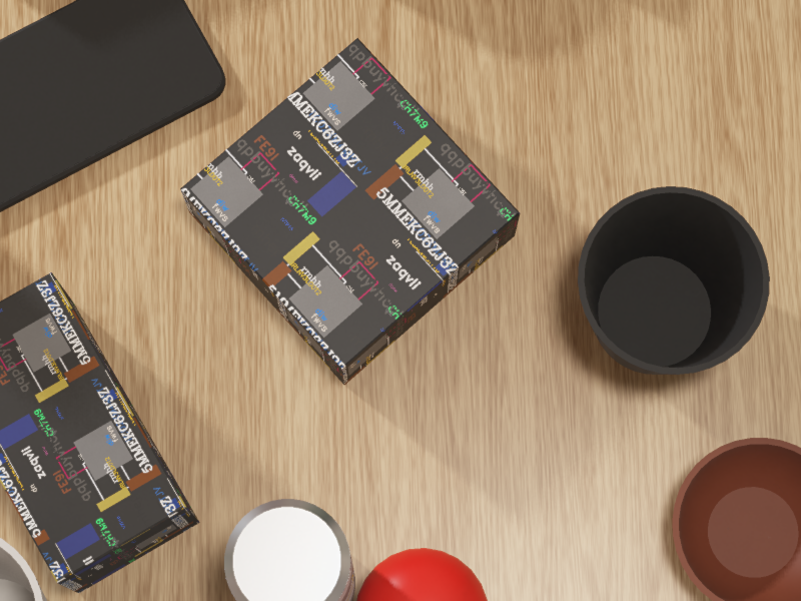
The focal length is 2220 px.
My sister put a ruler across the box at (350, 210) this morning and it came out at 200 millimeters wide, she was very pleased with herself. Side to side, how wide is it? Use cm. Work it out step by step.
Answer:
Actual span = 20.0 cm (your figure)
No estimate is needed, so the answer is 20.0 cm.
